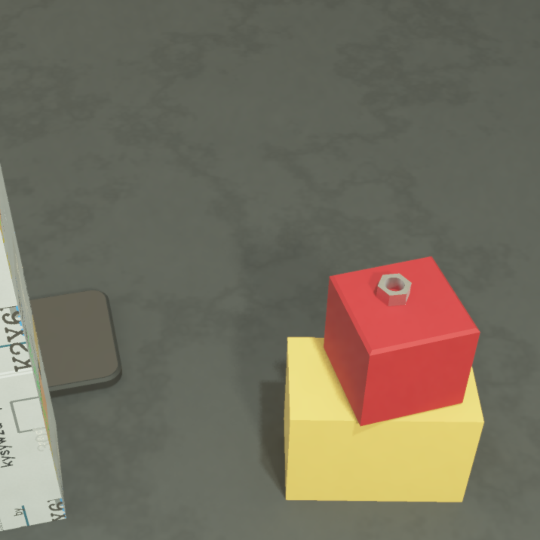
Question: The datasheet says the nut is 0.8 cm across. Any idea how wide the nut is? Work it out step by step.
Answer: Real size = 0.8 cm, as given
So the width is 0.8 cm.
